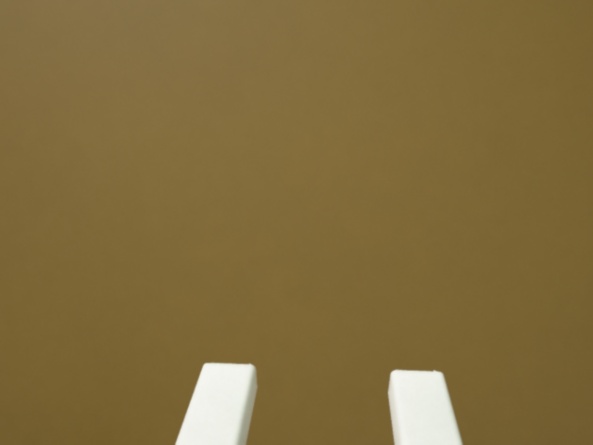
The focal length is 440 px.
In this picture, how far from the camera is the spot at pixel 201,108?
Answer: 235 mm
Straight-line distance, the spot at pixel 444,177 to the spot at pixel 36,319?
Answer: 243 mm
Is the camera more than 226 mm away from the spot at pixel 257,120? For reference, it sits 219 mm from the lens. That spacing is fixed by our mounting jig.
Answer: Nope
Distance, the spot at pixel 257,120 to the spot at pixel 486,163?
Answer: 116 mm
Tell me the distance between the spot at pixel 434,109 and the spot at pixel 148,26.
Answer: 141 mm
